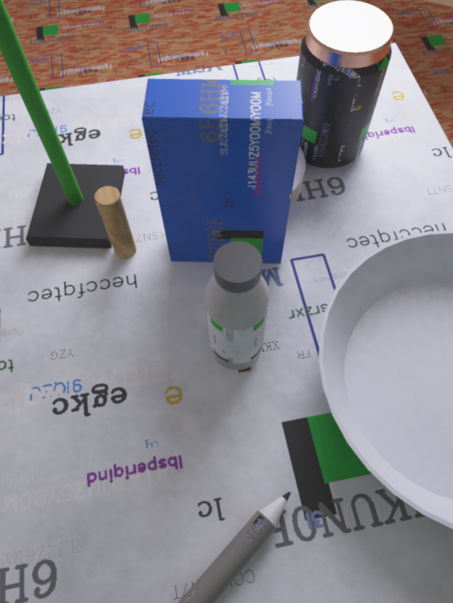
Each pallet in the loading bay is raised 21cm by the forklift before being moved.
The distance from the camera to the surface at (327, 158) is 49.4cm.
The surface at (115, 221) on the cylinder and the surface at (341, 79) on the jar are 22.2cm apart.
